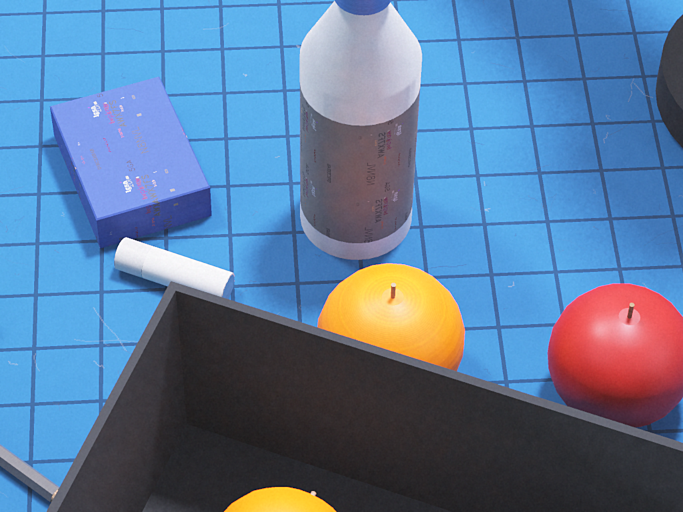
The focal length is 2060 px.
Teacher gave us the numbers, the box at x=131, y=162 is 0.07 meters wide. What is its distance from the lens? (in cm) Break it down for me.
Physical span ≈ 7.0 cm (your figure)
Edge pixels: (74, 184), (187, 138)
Span in pixels = √((187 − 74)² + (184 − 138)²) = 122 px
Depth = focal length × physical span ÷ span in pixels = 2060 × 7.0 ÷ 122 = 118.2 cm
